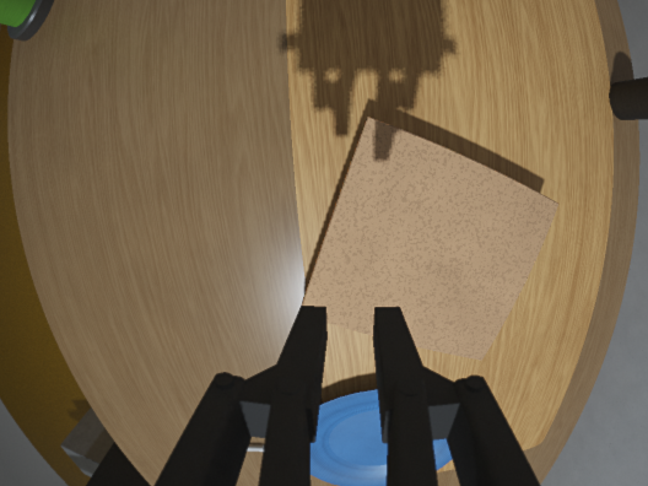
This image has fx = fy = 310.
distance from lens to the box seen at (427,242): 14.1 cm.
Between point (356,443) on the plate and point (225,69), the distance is 27.5 cm.
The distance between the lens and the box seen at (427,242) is 14.1 cm.
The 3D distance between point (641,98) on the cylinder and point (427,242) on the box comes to 17 cm.
